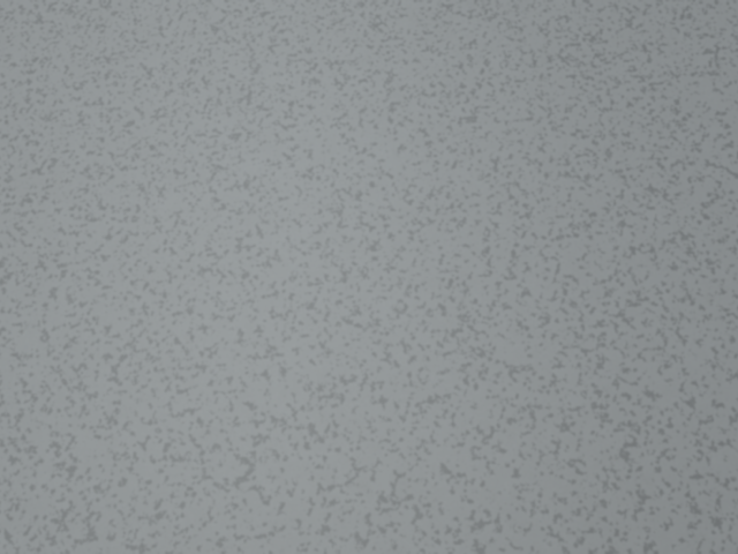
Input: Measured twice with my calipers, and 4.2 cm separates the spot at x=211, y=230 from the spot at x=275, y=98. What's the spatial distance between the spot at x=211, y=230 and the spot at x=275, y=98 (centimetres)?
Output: 4.2
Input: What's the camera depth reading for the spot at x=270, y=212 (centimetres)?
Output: 18.3
